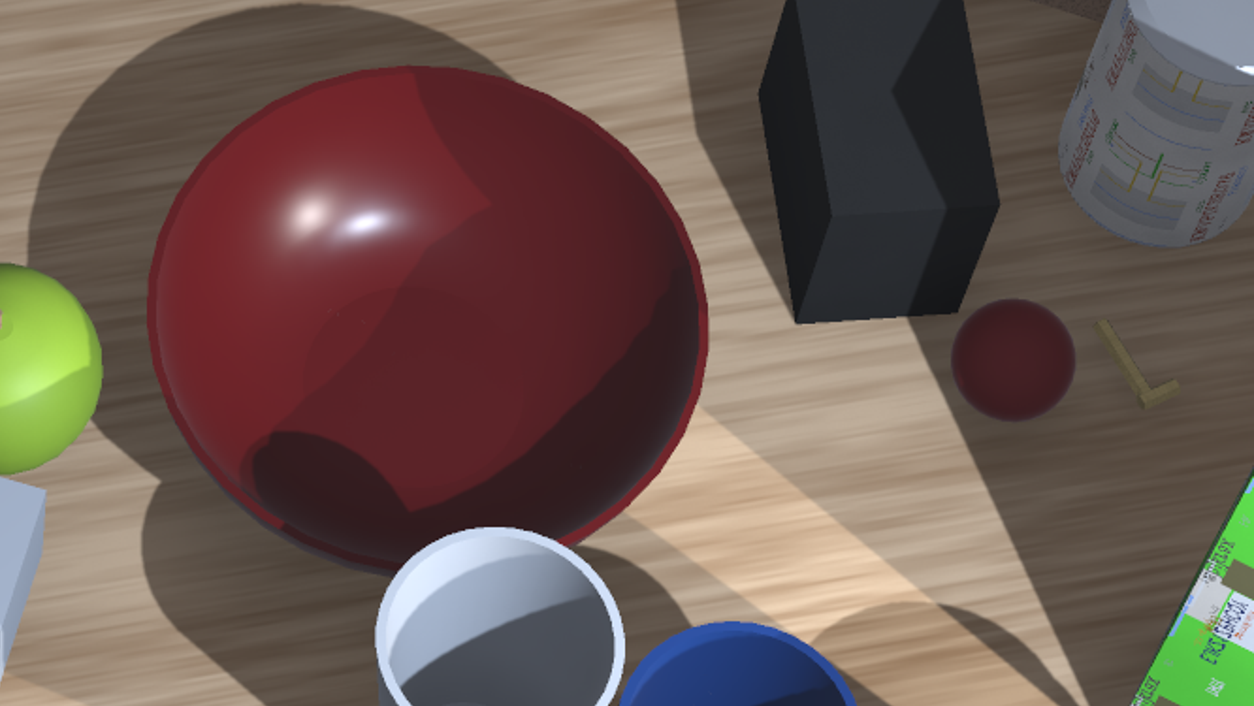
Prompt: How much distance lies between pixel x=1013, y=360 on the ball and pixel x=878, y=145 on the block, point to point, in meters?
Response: 0.08

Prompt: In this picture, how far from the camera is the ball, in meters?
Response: 1.81

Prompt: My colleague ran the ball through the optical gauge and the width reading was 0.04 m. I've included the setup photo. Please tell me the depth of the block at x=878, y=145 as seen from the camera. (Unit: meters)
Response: 1.84

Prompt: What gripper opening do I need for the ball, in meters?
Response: 0.04

